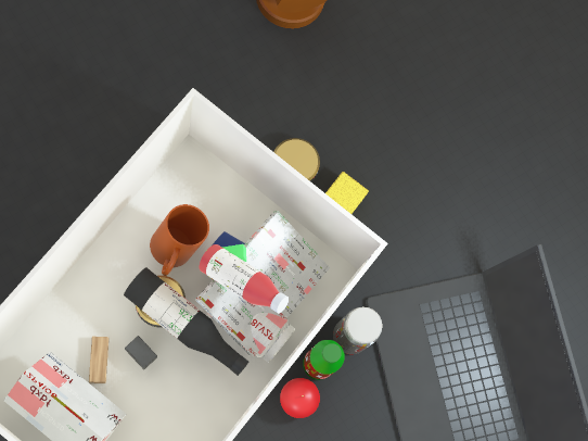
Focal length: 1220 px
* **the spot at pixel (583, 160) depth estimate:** 2.3 metres.
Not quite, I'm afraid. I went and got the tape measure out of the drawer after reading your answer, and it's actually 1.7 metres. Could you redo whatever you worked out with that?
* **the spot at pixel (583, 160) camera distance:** 1.7 metres.
